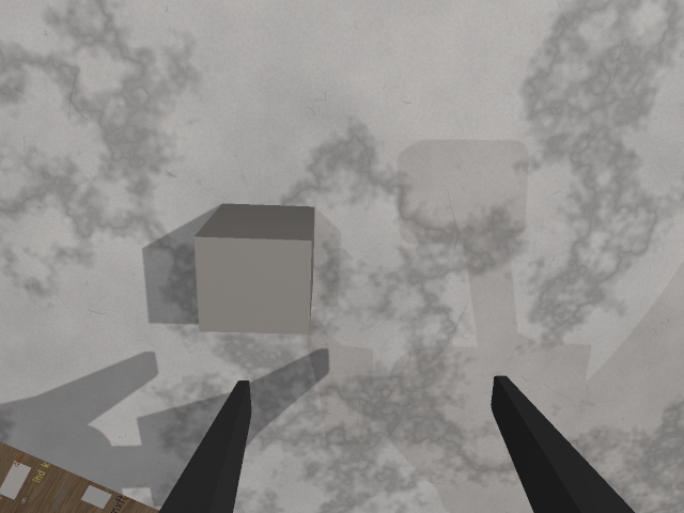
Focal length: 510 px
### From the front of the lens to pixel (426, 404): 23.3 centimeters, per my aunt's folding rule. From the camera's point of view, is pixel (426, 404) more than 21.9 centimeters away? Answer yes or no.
yes

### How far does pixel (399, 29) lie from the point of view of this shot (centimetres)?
around 18.1 centimeters

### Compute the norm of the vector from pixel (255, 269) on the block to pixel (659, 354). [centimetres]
around 18.6 centimeters

